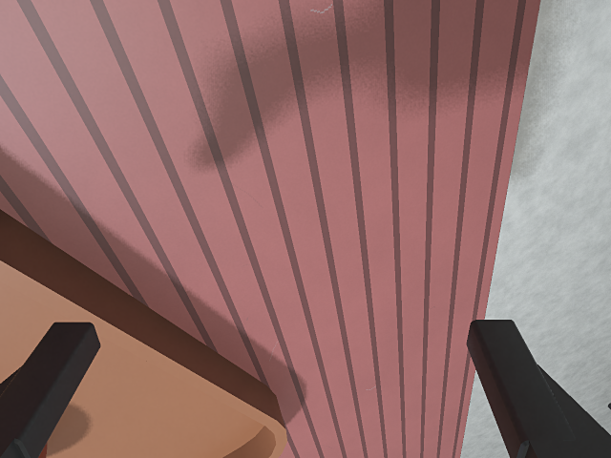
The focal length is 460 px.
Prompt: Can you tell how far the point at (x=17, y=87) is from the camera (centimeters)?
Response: Depth: 11.9 cm.

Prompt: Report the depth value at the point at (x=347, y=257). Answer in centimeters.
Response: About 19.8 cm from the camera.

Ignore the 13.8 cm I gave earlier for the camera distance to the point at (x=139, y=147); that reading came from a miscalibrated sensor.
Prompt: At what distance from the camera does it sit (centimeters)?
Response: 13.9 cm from the camera.

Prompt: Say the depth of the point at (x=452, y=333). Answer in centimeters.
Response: It's 26.6 cm away.

